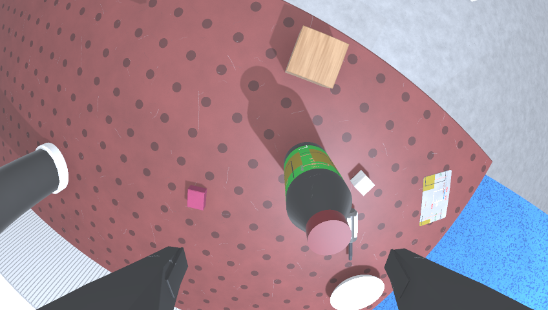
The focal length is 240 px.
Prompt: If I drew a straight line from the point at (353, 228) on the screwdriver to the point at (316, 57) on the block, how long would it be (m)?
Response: 0.215

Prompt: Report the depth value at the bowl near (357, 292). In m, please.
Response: 0.353

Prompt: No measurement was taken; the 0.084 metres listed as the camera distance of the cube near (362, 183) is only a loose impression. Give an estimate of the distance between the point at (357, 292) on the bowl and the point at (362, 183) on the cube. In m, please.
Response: 0.229

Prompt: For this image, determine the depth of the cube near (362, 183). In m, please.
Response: 0.27

